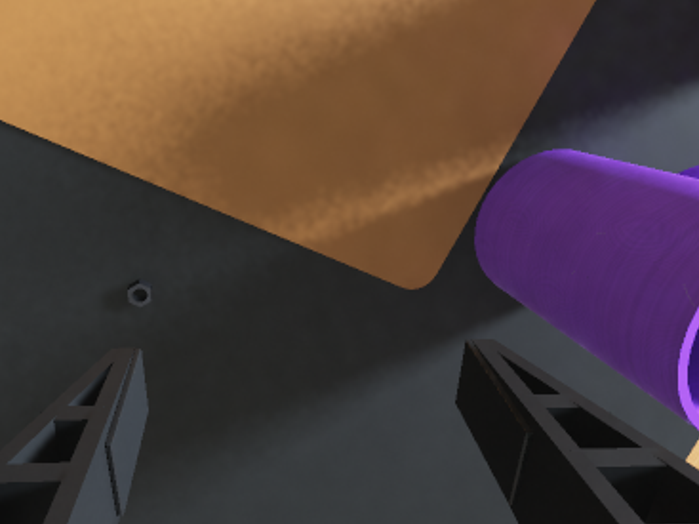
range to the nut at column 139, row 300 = 20 cm.
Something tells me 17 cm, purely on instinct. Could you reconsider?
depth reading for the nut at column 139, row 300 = 20 cm.
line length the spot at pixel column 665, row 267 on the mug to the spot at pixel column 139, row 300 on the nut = 18 cm.
